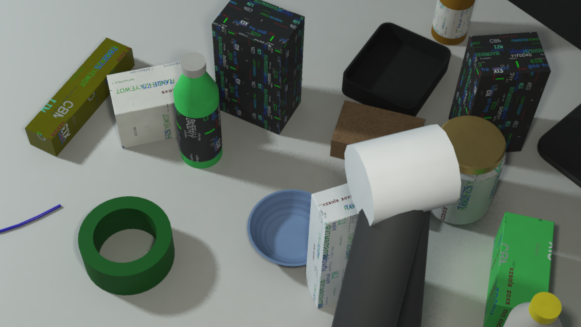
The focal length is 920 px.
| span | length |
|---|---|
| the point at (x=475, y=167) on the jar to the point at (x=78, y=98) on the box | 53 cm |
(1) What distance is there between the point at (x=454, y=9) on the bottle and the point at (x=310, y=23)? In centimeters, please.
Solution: 21.5
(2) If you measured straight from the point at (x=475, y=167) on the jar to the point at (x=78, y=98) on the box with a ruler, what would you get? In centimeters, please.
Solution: 53
